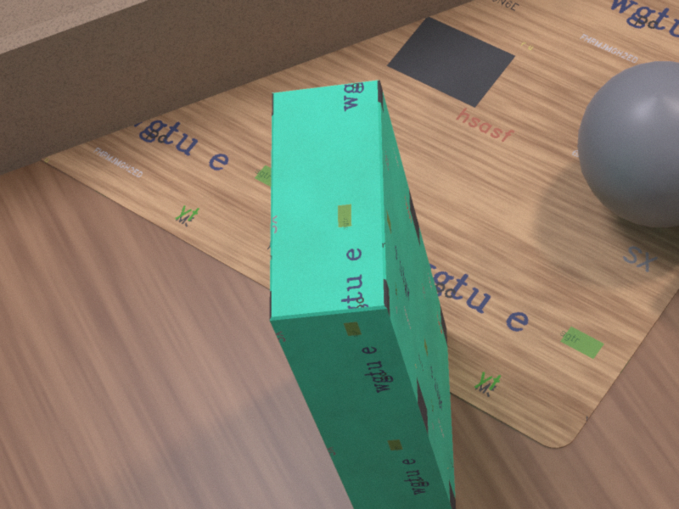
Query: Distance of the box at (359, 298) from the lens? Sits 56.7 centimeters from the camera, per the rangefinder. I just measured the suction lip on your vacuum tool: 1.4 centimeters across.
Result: 56.7 centimeters.
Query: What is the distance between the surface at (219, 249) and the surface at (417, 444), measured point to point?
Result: Around 20.1 centimeters.
